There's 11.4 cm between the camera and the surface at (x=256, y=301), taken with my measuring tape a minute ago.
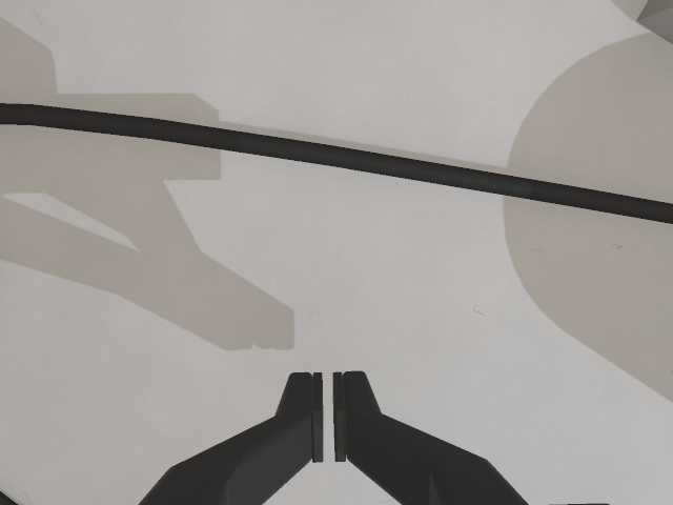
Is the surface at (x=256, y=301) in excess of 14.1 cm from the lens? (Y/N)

N

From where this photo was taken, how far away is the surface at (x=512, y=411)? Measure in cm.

roughly 11.9 cm

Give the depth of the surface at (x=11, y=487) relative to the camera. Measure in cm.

roughly 12.1 cm

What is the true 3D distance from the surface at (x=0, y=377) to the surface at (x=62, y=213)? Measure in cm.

roughly 3.6 cm

